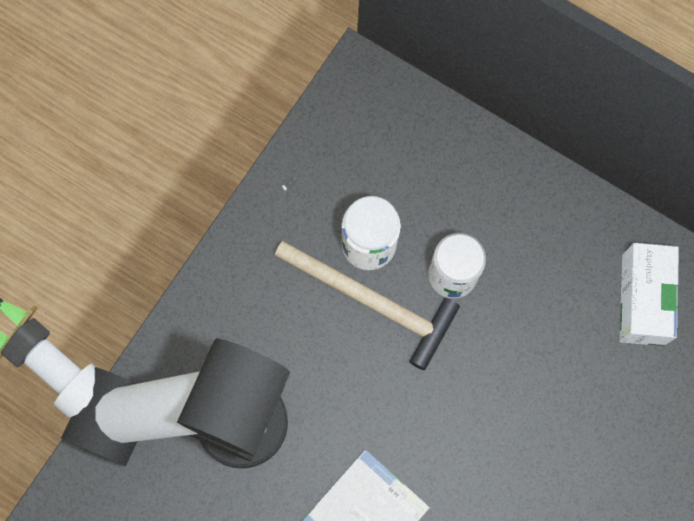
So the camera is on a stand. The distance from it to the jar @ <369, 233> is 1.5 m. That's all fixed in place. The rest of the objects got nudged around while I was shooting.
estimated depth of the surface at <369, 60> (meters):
1.68
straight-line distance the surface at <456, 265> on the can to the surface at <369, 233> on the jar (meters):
0.12
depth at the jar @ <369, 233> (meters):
1.5
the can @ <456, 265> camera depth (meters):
1.5
